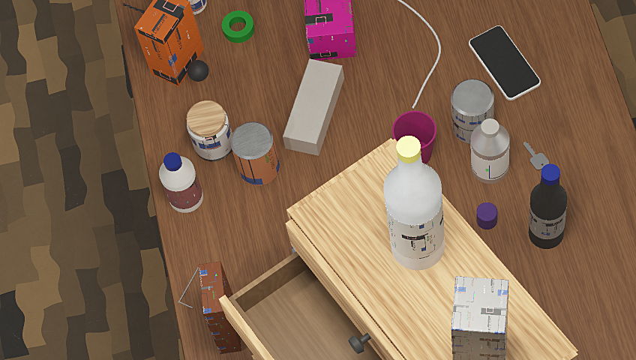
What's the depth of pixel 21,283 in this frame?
3.79 metres
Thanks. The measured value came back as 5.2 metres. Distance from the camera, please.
5.2 metres
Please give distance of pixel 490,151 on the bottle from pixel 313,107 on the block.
0.47 metres
